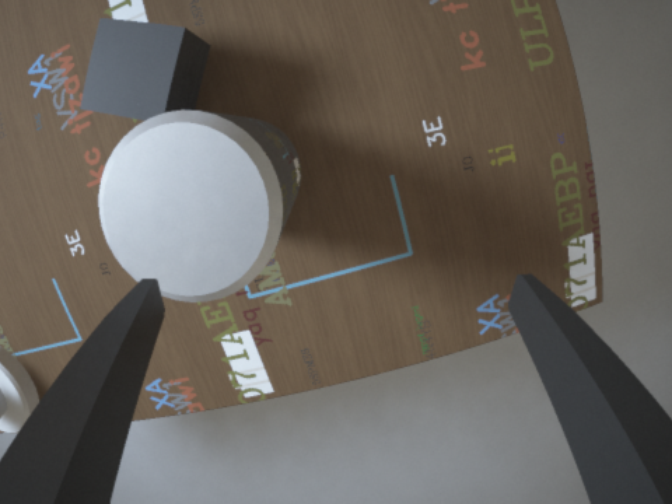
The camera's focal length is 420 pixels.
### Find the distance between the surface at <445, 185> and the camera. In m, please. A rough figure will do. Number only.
0.25

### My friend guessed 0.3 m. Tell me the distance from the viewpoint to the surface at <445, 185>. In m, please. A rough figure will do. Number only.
0.25

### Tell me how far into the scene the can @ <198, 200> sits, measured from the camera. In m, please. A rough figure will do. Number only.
0.13

